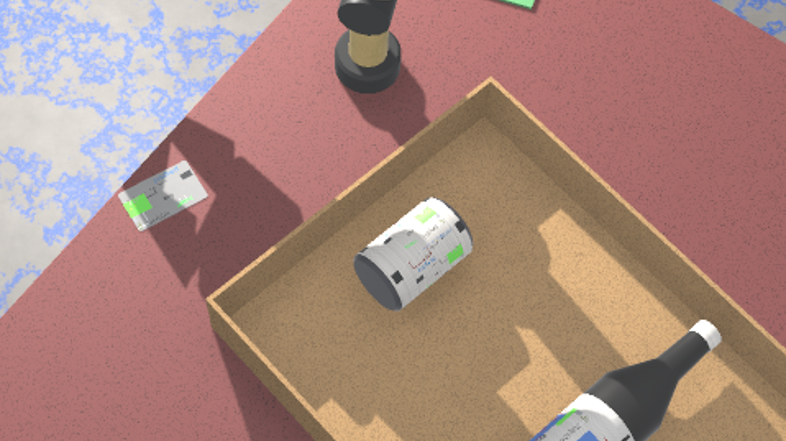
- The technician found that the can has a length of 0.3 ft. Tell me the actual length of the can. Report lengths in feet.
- 0.3 ft.
